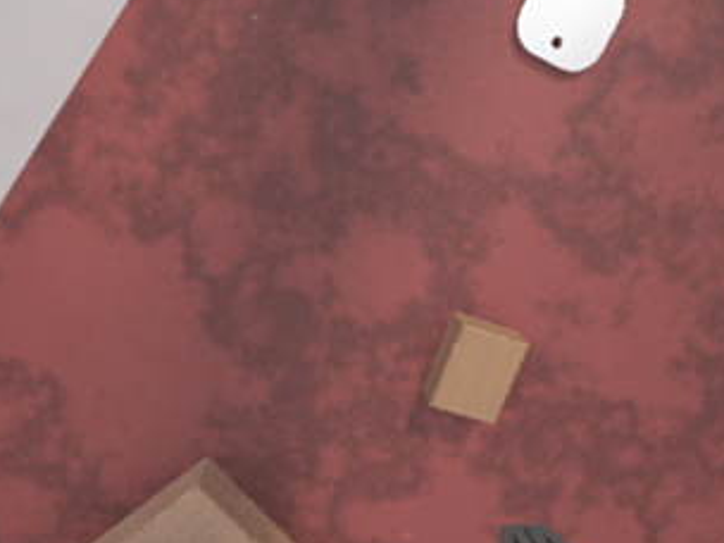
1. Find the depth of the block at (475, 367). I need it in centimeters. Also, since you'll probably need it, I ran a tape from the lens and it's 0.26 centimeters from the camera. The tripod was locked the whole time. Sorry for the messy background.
Roughly 20.6 centimeters. The 0.26 centimeters figure must have the wrong number or unit.
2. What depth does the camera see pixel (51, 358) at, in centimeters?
Approximately 21.1 centimeters.
